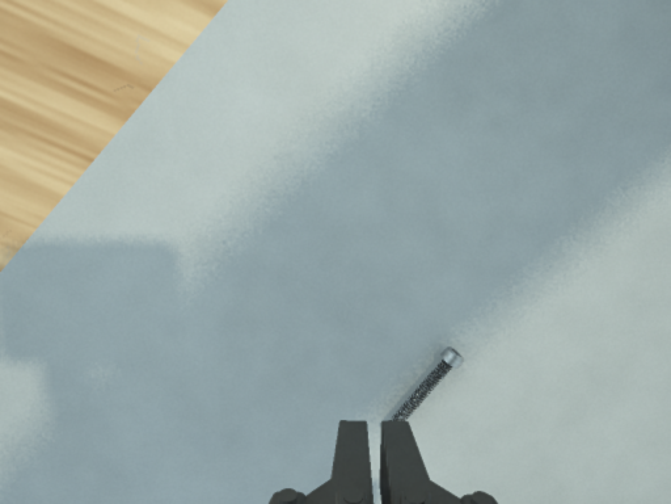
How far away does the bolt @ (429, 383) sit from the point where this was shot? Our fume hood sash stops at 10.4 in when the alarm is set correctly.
7 in
